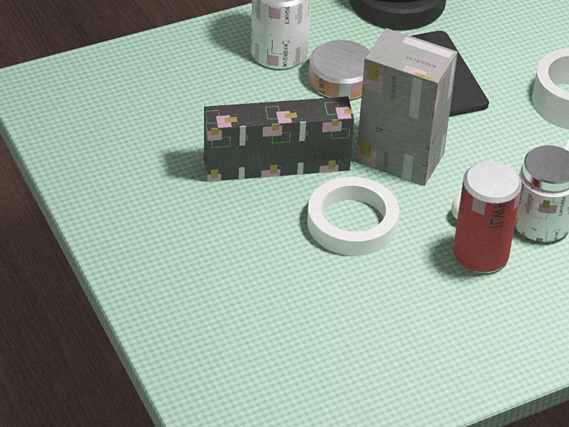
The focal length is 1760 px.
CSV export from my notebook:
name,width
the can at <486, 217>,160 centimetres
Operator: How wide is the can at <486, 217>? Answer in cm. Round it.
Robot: That 160 centimetres doesn't fit this picture. I'd estimate 6 centimetres.
